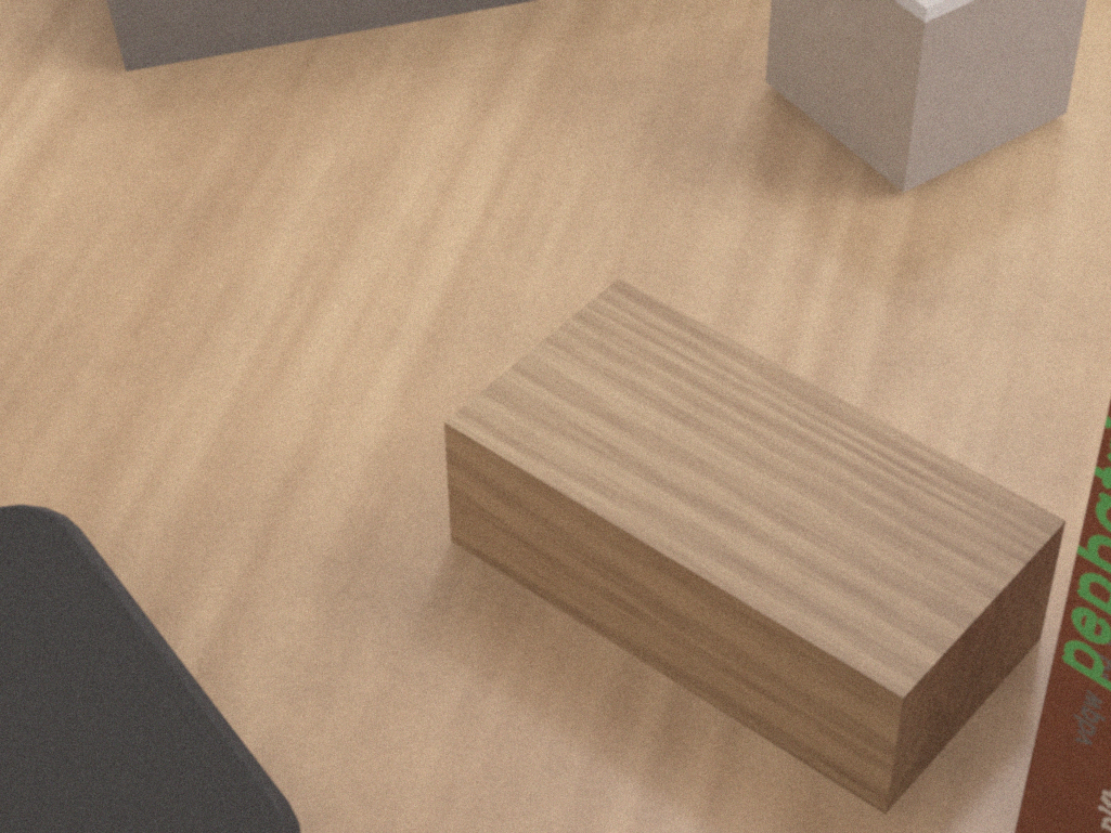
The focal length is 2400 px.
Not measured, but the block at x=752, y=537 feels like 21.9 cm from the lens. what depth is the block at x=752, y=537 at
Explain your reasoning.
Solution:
Actual span ≈ 4.0 cm
Opposite edges: (655, 668), (829, 392)
Span in pixels = √((829 − 655)² + (668 − 392)²) = 326 px
Distance from the camera = focal length × actual span / span in pixels = 2400 × 4.0 / 326 = 29.4 cm
